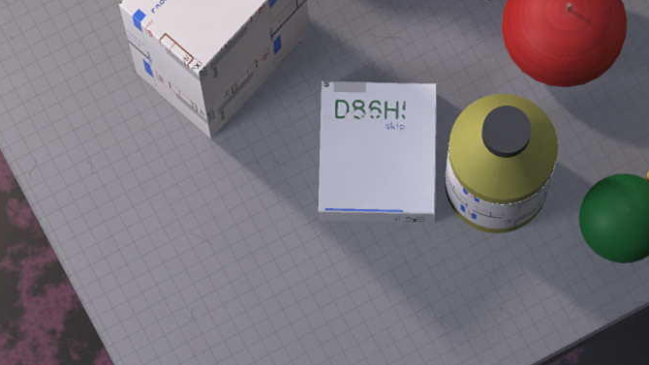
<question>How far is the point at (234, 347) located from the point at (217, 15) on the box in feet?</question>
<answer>0.8 feet</answer>
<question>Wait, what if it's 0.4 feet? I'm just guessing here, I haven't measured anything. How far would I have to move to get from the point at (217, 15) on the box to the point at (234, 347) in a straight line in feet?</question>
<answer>0.8 feet</answer>
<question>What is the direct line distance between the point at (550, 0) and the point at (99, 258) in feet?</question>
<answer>1.1 feet</answer>
